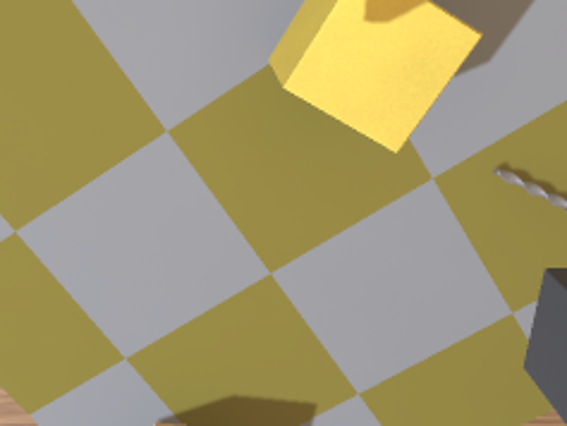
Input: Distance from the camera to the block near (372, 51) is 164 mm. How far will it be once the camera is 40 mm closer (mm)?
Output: 124 mm
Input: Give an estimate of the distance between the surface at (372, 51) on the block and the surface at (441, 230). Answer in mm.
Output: approximately 80 mm
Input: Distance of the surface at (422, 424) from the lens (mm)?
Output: approximately 257 mm
